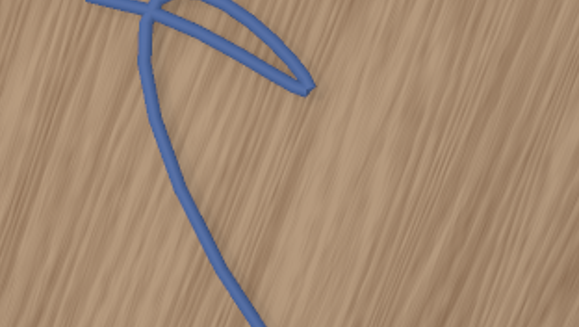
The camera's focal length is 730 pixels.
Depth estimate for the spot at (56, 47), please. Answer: About 29.7 centimetres from the camera.
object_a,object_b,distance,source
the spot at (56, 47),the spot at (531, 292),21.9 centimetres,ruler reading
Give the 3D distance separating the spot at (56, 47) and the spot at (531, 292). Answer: It comes to 21.9 centimetres.
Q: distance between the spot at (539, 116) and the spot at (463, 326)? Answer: It comes to 9.2 centimetres.
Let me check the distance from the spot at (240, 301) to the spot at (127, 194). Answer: Straight line: 6.4 centimetres.
